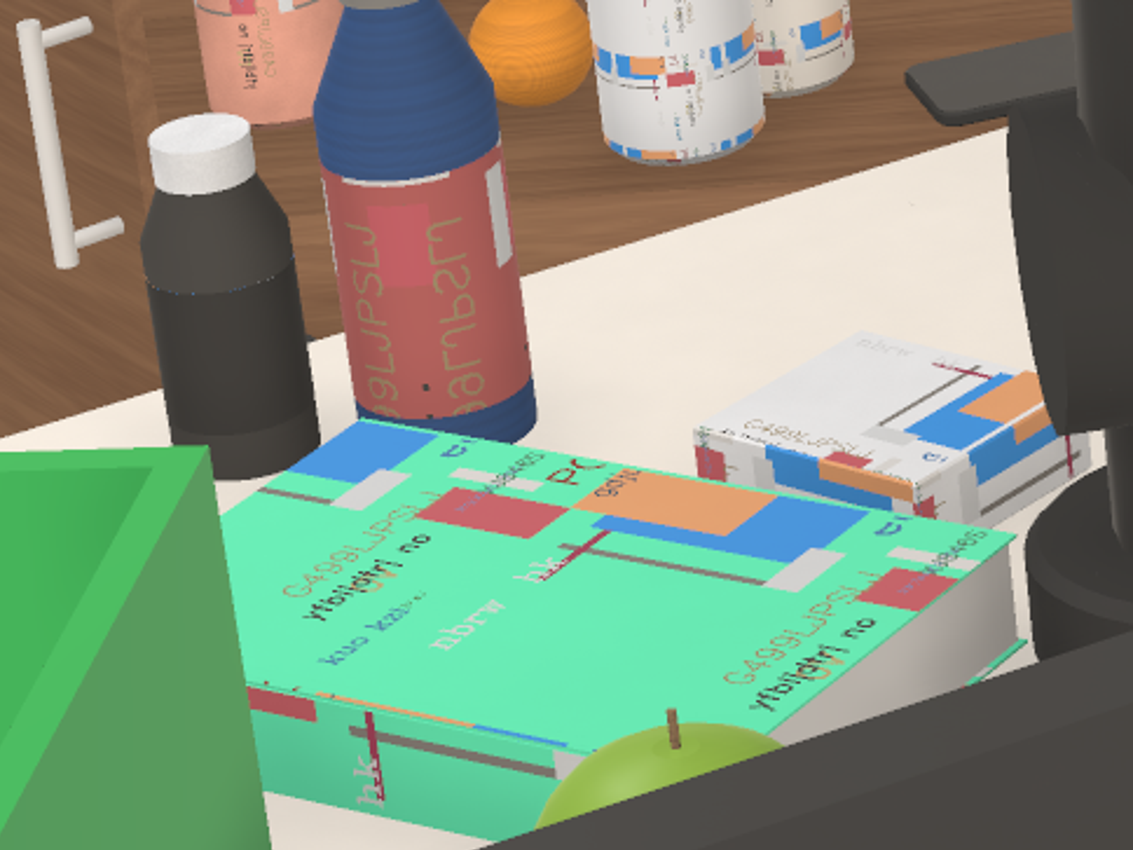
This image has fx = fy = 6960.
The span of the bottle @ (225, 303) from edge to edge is 4 centimetres.
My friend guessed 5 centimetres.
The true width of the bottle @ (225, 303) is 4 centimetres.
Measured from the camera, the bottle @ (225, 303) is 204 centimetres away.
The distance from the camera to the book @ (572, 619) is 187 centimetres.
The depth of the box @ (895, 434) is 196 centimetres.
